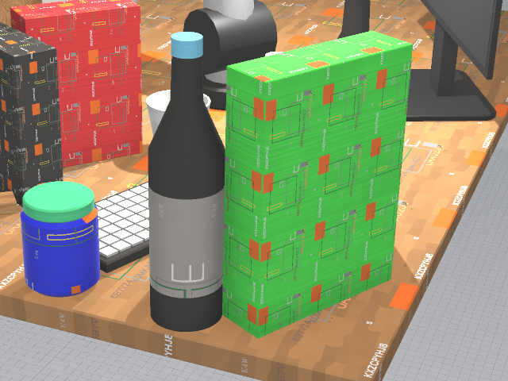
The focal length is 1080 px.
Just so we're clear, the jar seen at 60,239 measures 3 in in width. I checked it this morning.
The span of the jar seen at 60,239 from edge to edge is 3 in.
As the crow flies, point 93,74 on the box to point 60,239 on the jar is 14 in.
